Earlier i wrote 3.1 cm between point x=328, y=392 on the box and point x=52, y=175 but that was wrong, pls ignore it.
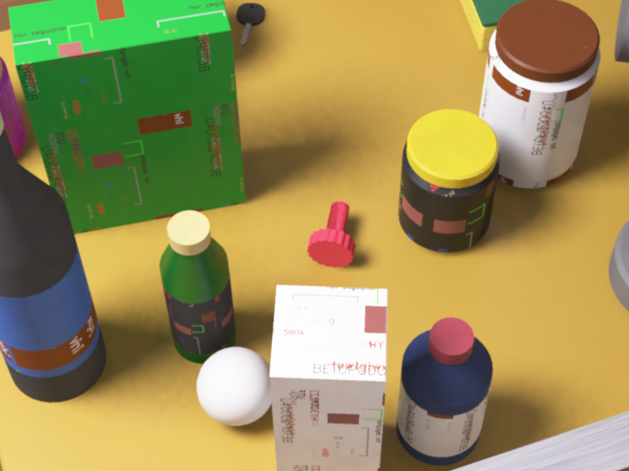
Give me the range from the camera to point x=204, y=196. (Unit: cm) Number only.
108.8

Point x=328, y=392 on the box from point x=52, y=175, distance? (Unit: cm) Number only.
33.7

